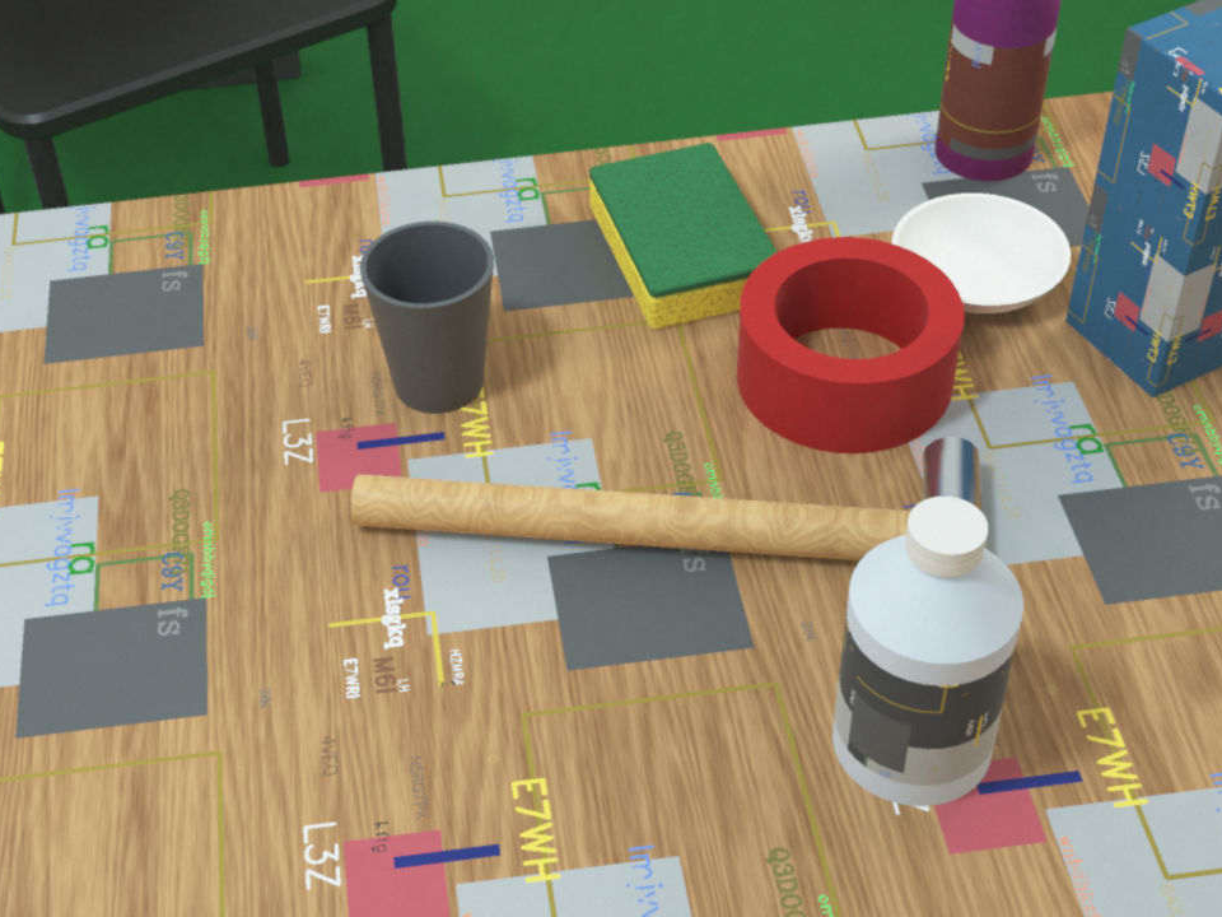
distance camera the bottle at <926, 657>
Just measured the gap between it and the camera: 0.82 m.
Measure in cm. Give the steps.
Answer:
Distance ≈ 82.0 cm (given)
Answer: 82.0 cm
